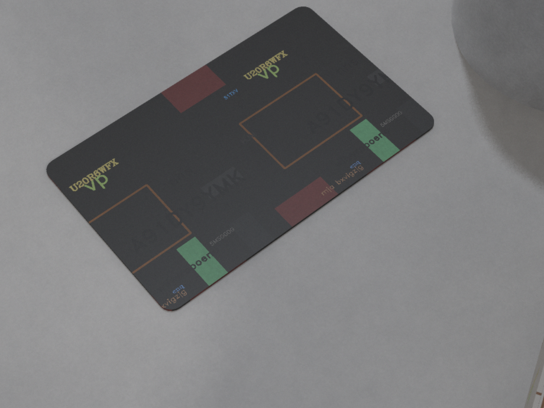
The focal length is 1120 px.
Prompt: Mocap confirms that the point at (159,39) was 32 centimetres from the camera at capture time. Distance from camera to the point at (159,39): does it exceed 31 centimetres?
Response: Yes

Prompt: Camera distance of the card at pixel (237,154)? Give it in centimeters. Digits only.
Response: 30

